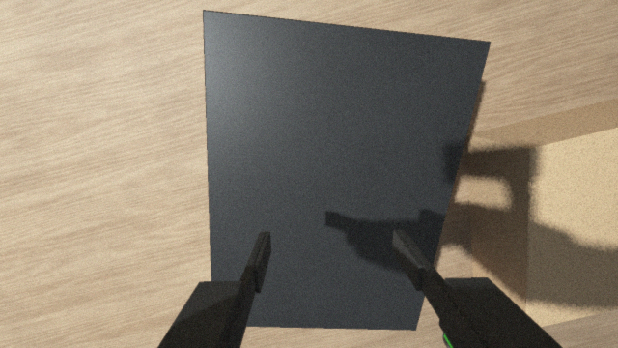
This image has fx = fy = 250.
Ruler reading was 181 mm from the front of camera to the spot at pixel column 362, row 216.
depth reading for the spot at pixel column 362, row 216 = 181 mm
